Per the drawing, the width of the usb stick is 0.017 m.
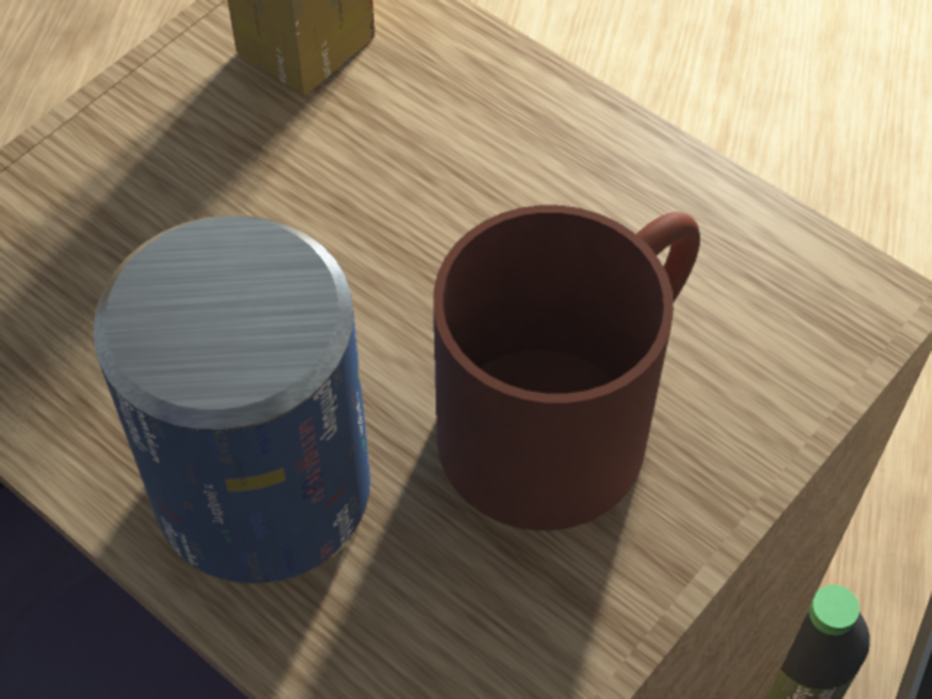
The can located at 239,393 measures 0.07 m across.
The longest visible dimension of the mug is 0.11 m.
